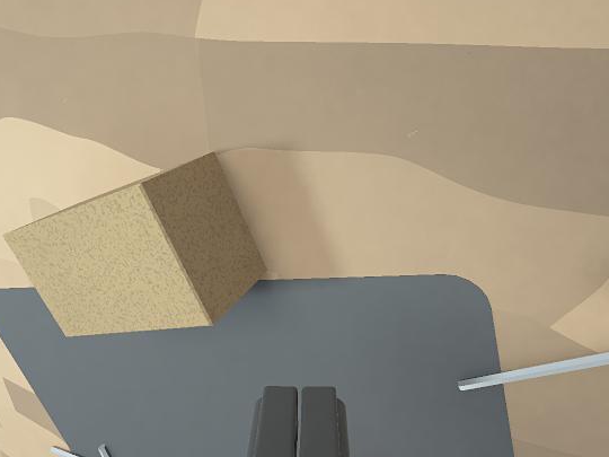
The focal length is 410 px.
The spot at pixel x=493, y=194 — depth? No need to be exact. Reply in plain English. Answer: 12 cm or so.
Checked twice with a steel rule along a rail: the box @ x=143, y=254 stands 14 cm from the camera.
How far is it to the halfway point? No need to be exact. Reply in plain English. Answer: That would be 7 cm.
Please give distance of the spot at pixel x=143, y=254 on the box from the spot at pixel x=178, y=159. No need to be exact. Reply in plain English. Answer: 5 cm
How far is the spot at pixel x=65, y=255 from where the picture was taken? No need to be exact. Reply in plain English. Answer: The depth is 16 cm.
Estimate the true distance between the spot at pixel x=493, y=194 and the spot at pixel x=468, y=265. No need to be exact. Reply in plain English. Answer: I get 3 cm.
